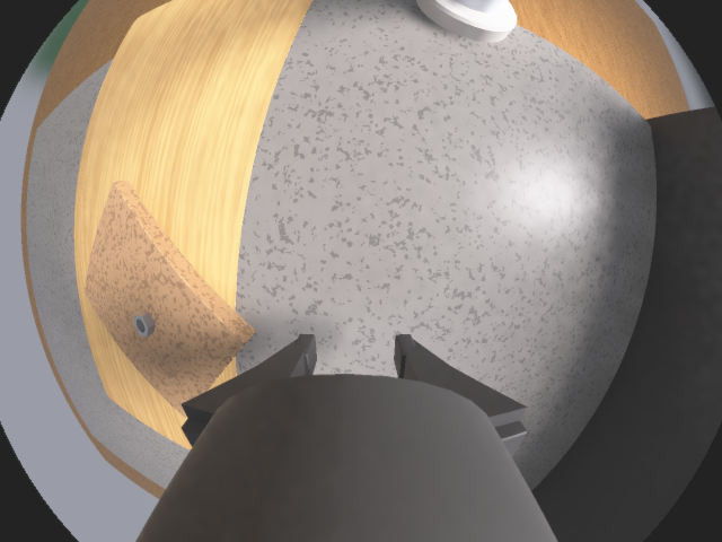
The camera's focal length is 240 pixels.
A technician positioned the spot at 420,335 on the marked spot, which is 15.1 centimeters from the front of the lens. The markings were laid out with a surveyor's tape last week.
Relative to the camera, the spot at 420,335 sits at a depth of 15.1 centimeters.
